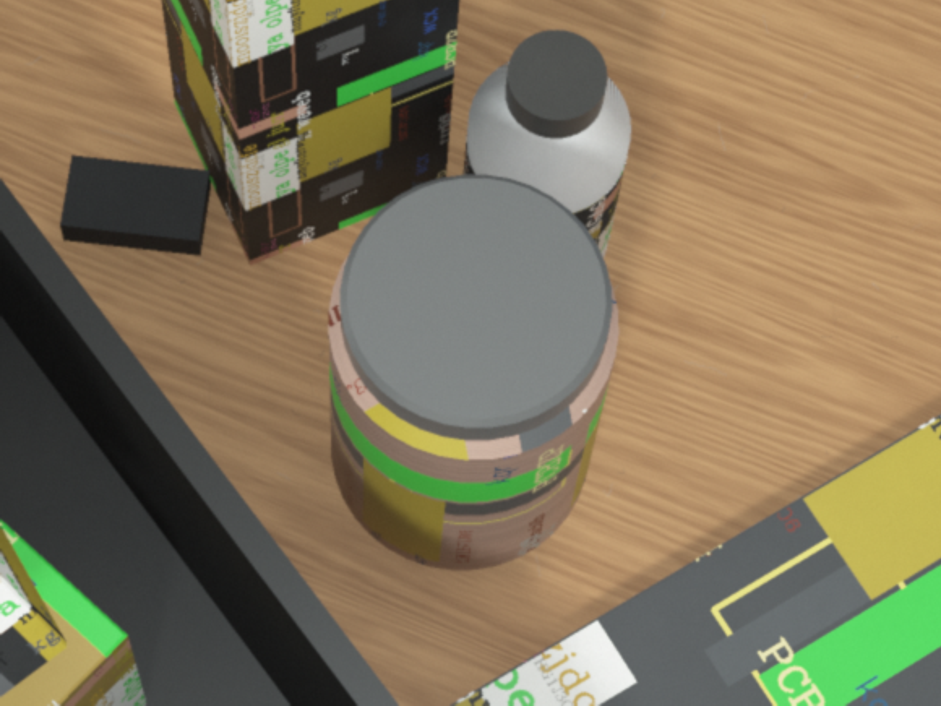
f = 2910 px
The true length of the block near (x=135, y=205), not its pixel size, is 5 centimetres.
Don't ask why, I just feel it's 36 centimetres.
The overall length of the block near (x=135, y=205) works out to 5 centimetres.
